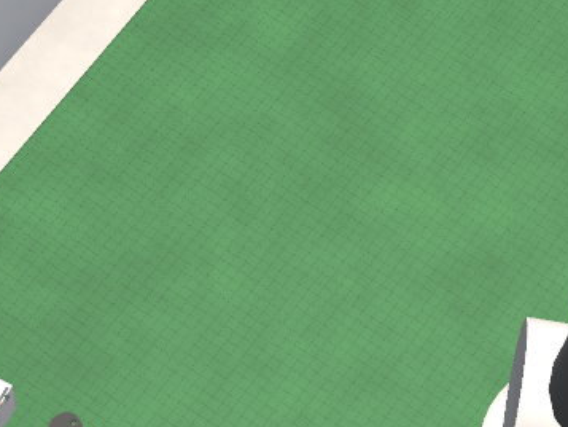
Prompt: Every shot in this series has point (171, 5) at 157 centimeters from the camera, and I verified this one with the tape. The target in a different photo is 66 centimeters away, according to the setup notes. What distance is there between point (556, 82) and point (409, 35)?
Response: In the real scene, point (556, 82) and point (409, 35) are separated by 12 centimeters, point to point.

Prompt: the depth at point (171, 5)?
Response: The camera sees point (171, 5) at a depth of 157 centimeters.

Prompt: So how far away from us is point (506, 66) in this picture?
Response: Point (506, 66) has a depth from the camera of 156 centimeters.

